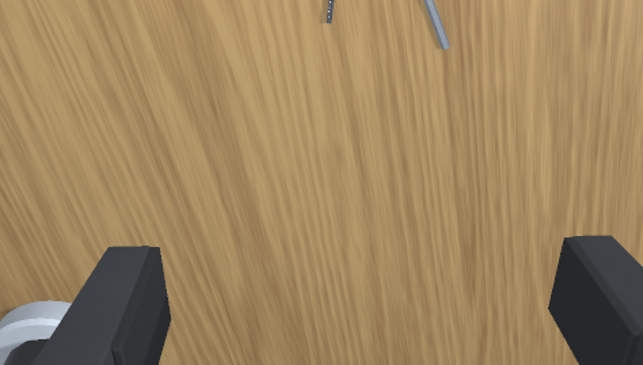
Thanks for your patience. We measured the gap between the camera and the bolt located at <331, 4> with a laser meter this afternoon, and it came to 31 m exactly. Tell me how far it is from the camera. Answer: 31 m can't be right. It looks like about 31 cm.
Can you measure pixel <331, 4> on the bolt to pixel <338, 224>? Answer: 14 cm
